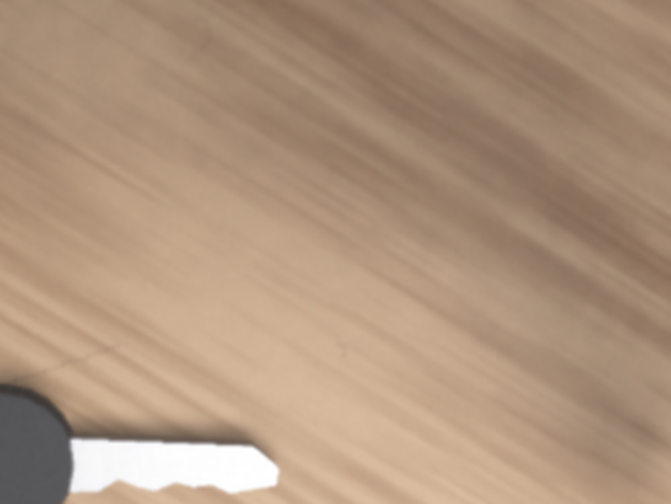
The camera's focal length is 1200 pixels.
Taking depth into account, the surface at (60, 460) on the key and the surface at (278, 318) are 3.1 centimeters apart.
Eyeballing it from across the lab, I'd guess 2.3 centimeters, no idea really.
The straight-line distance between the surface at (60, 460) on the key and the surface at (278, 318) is 3.1 centimeters.
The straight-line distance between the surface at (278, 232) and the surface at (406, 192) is 1.5 centimeters.
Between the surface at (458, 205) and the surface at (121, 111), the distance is 4.1 centimeters.
